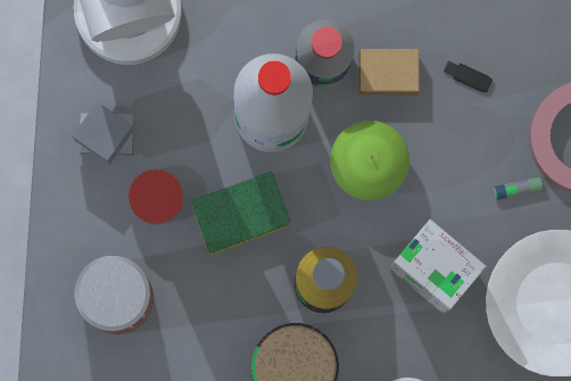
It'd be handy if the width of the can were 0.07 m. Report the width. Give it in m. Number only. 0.08
